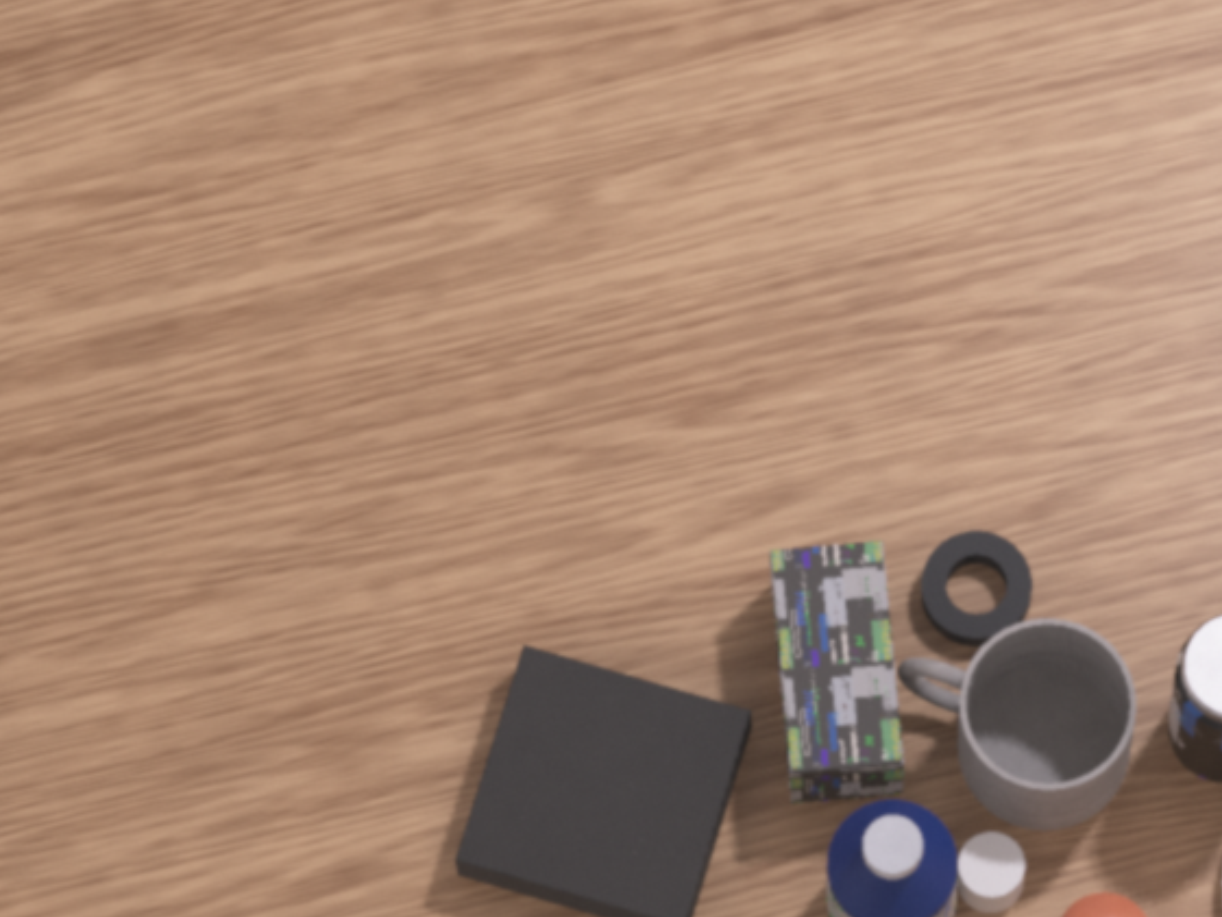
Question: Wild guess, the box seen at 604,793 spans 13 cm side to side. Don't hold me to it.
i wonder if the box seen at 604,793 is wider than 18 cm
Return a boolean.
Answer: false

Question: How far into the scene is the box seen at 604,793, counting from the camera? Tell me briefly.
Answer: Its depth is about 436 cm.

